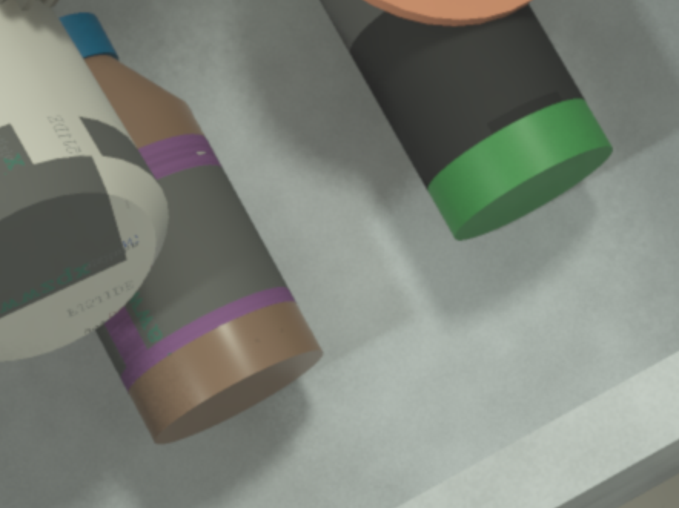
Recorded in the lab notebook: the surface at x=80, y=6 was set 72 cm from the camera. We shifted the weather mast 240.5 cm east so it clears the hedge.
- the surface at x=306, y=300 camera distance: 69.8 cm
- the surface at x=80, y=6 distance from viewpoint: 72 cm
